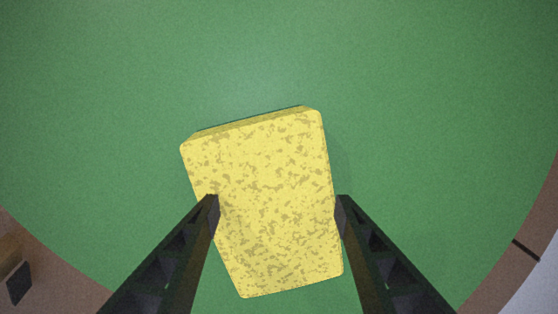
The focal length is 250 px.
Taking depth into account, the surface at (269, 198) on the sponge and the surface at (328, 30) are 9.5 cm apart.
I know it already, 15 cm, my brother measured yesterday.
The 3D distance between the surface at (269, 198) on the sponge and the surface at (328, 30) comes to 15 cm.
